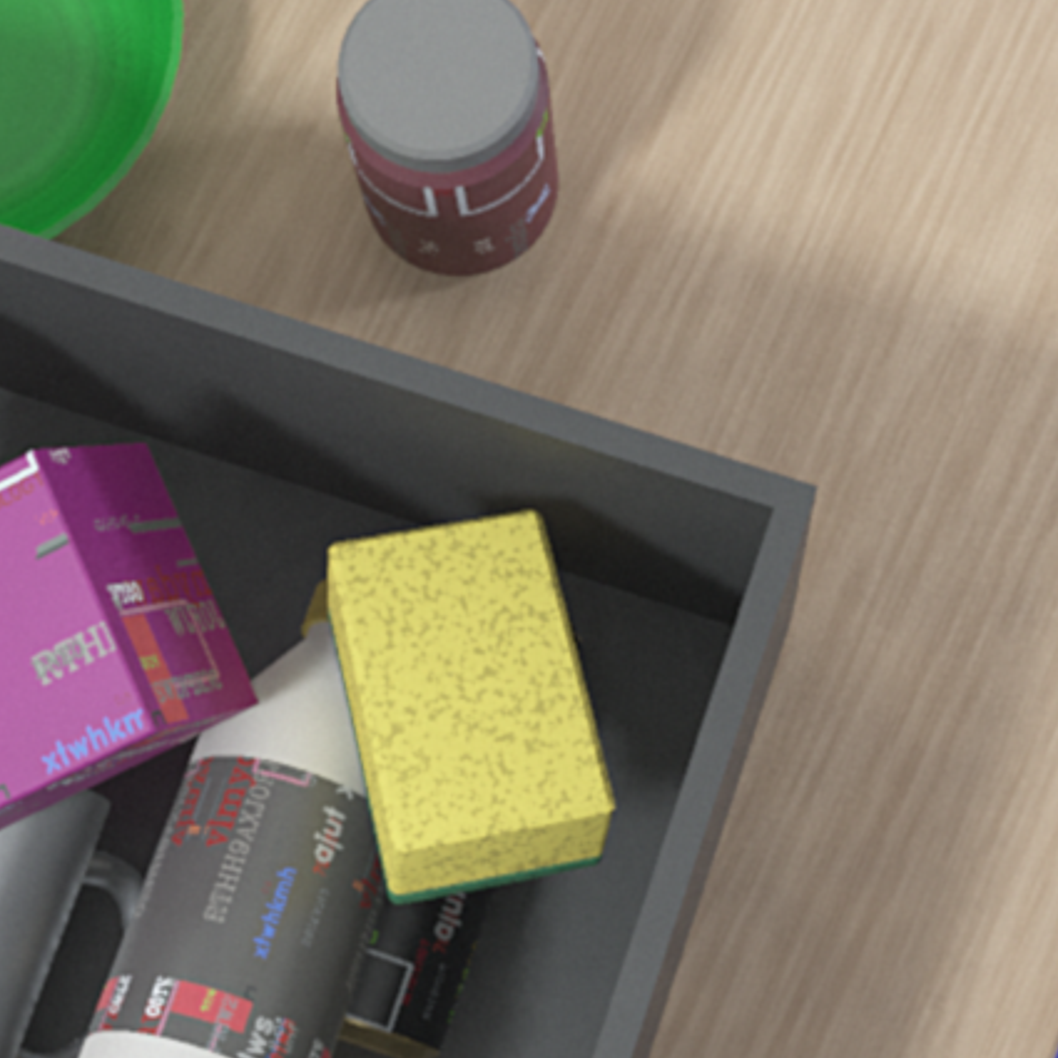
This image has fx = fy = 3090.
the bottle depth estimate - 79.3 cm
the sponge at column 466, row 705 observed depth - 78.8 cm
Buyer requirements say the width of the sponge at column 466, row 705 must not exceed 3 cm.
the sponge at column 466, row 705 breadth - 5.9 cm
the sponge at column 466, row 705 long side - 9.4 cm
